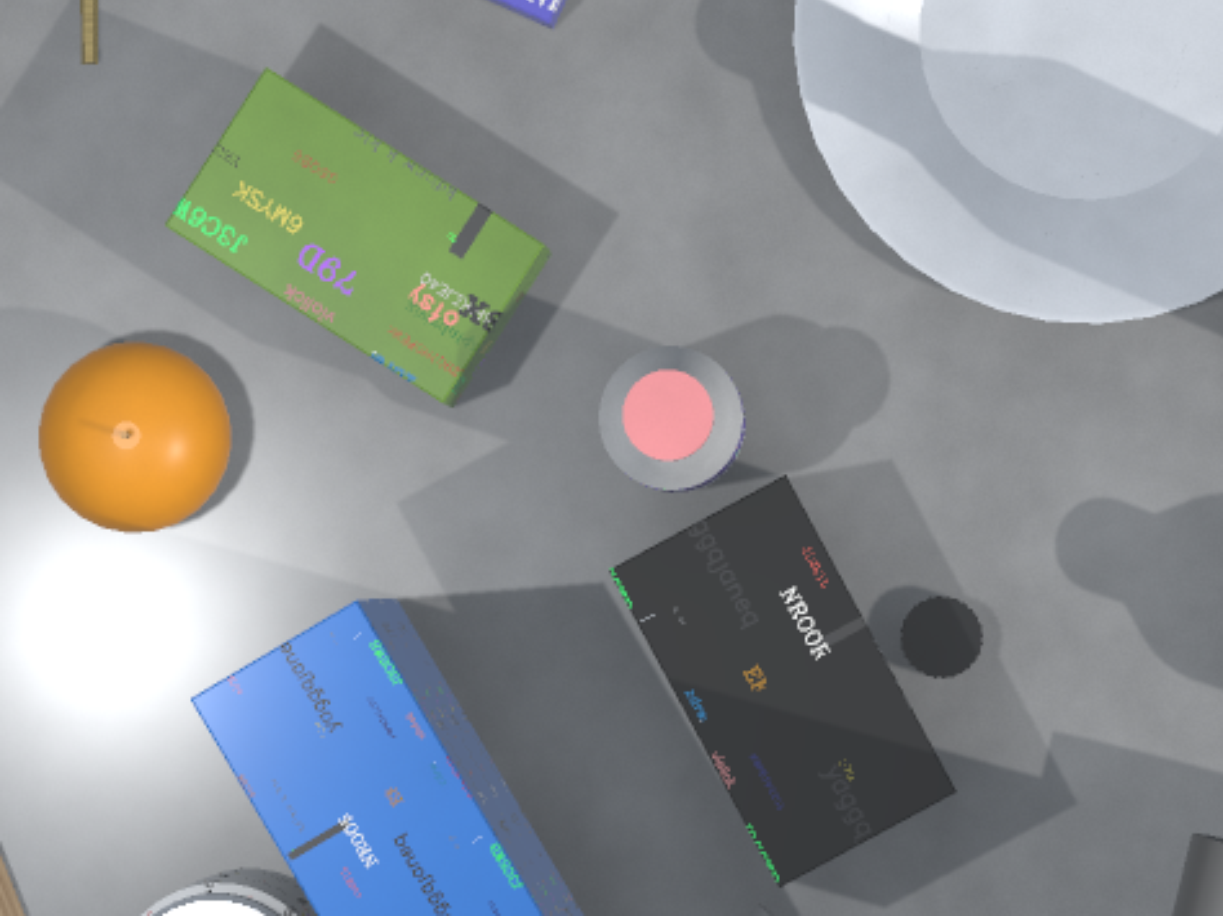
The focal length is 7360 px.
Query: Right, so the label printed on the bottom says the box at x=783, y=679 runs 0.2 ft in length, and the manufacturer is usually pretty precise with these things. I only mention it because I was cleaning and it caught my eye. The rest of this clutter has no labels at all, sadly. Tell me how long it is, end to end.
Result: 0.2 ft
